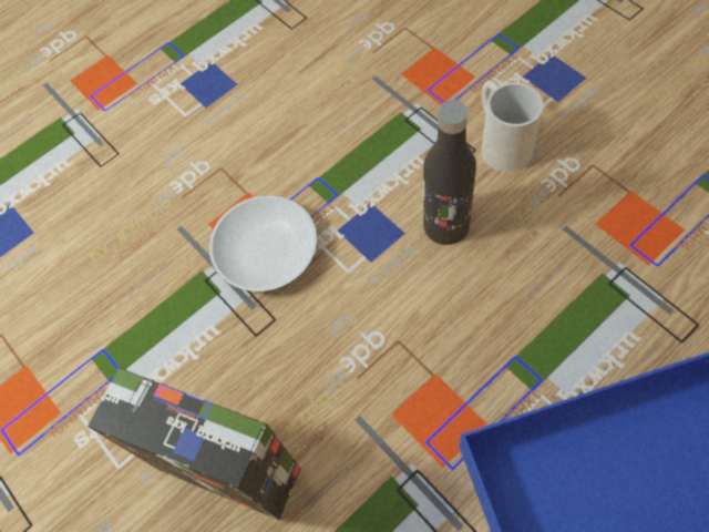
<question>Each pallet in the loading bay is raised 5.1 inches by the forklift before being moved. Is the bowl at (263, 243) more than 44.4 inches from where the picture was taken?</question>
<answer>No.</answer>
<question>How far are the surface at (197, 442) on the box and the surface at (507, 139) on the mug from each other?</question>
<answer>Close to 20.9 inches.</answer>
